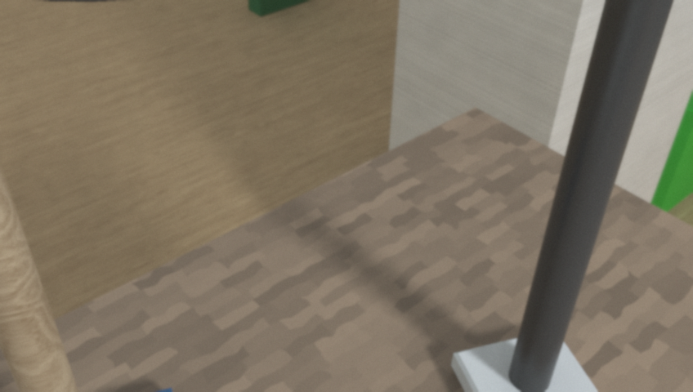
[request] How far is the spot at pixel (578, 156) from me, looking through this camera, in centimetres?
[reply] Around 30 centimeters
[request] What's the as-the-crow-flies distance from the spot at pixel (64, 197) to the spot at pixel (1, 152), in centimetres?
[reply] Around 32 centimeters
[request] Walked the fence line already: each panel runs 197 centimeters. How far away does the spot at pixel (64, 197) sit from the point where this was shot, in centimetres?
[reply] Around 200 centimeters
